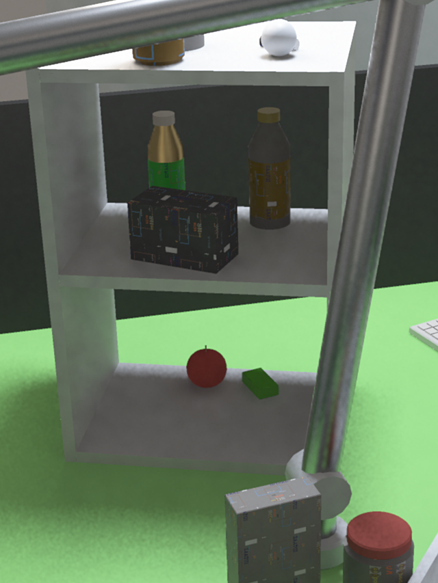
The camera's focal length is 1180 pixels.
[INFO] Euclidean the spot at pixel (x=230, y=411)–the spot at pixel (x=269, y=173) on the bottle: 0.36 metres
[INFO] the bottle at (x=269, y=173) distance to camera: 1.58 metres
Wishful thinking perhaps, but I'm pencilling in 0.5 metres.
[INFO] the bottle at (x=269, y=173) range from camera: 1.58 metres
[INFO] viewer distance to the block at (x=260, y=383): 1.73 metres
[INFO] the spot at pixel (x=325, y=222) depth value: 1.63 metres
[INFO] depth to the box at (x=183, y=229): 1.48 metres
